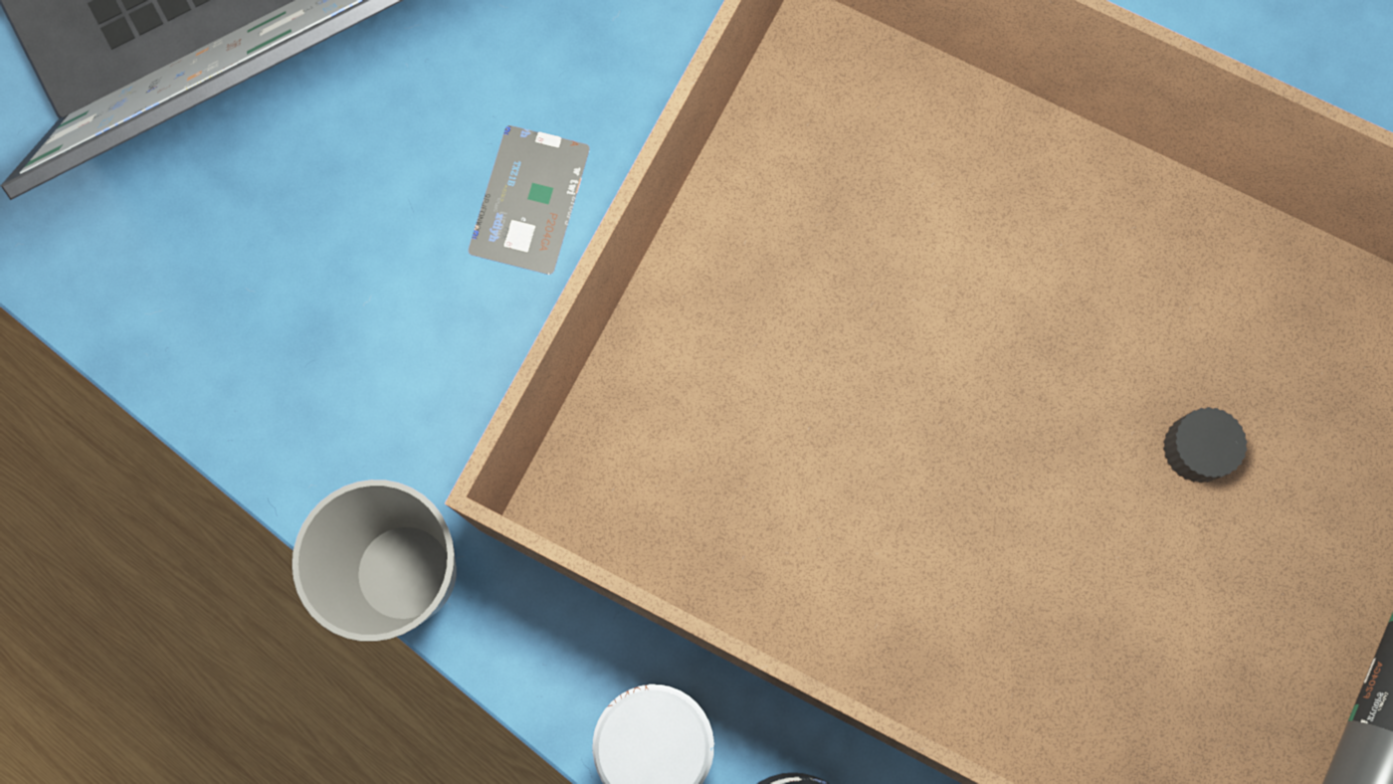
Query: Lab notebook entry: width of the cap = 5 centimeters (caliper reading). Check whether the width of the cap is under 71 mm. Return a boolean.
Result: true
